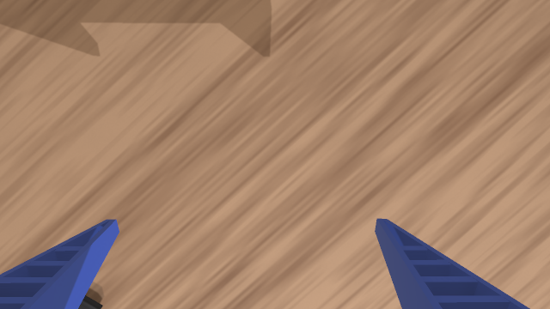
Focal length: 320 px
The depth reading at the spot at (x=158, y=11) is 17.4 centimetres.
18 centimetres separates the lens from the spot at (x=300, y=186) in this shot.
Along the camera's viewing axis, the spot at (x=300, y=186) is 18 centimetres out.
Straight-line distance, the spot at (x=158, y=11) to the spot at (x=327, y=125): 11.1 centimetres.
